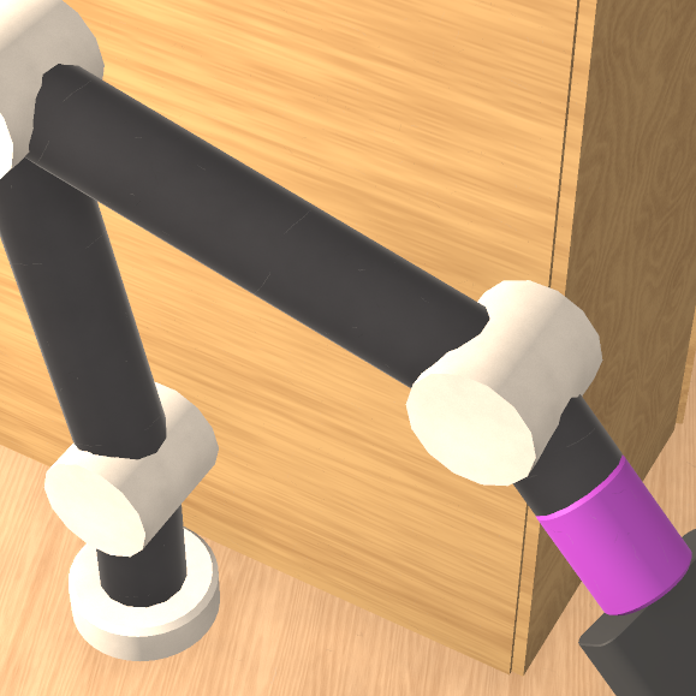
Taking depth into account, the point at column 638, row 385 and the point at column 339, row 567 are 241 millimetres apart.
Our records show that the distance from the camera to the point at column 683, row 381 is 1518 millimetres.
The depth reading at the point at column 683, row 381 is 1518 millimetres.
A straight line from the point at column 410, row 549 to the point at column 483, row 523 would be 79 millimetres long.
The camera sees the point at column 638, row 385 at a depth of 1380 millimetres.
